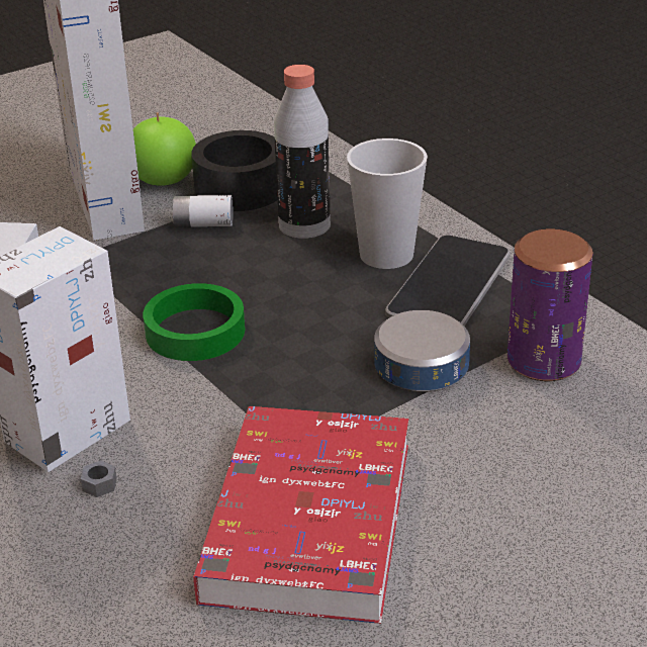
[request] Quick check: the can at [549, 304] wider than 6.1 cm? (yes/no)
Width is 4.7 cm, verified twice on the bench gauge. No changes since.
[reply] No
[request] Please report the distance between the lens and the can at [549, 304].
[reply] That's 79.7 cm.
